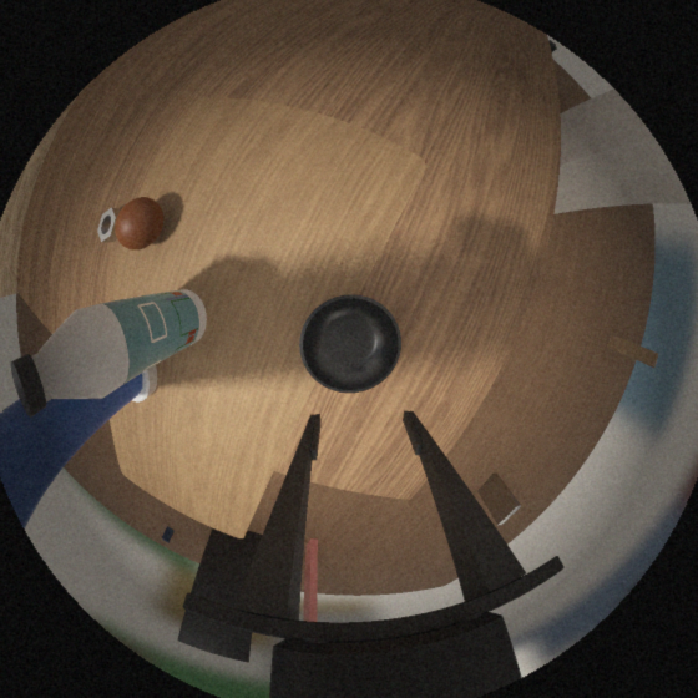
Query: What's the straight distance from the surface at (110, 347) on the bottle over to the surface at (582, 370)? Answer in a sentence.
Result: The segment joining the surface at (110, 347) on the bottle and the surface at (582, 370) has a length of 262.6 cm.
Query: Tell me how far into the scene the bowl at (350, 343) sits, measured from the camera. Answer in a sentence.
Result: Measured from the camera, the bowl at (350, 343) is 21.9 cm away.
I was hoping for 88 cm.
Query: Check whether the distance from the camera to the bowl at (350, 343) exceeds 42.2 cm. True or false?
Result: False.
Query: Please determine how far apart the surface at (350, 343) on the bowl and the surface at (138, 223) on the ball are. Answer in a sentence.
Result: The segment joining the surface at (350, 343) on the bowl and the surface at (138, 223) on the ball has a length of 24.2 cm.
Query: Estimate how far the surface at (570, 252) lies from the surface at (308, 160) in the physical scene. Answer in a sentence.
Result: The straight-line distance between the surface at (308, 160) and the surface at (570, 252) is 195.2 cm.
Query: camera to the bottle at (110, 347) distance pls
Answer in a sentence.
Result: Seen from the camera, the bottle at (110, 347) lies at a depth of 8.2 cm.
